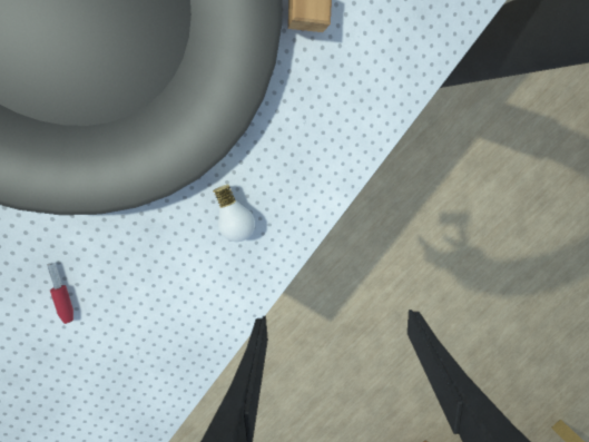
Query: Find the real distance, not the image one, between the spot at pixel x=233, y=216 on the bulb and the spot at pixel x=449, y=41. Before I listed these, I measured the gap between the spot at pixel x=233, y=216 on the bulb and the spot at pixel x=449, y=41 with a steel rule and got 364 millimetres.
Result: It comes to 364 millimetres.
